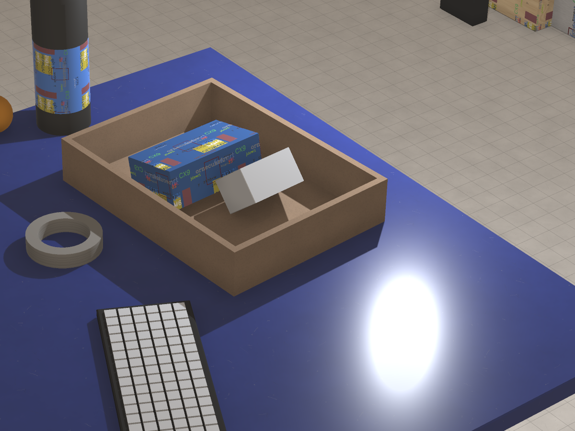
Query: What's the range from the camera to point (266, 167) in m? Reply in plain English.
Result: It's 2.67 m away.
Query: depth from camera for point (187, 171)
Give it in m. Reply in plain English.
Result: About 2.67 m from the camera.
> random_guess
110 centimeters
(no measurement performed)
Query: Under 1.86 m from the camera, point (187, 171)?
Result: No
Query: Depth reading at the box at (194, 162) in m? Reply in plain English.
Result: The box at (194, 162) sits about 2.68 m away.
